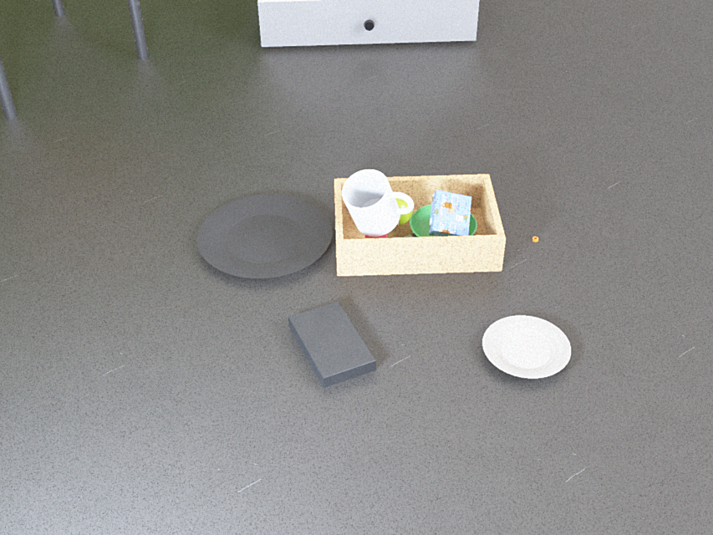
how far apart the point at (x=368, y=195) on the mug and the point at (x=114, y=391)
~58 centimeters.
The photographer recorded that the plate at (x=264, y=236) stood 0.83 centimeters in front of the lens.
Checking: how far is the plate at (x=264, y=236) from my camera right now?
0.83 centimeters can't be right. It looks like about 172 centimeters.
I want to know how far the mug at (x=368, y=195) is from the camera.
~167 centimeters.
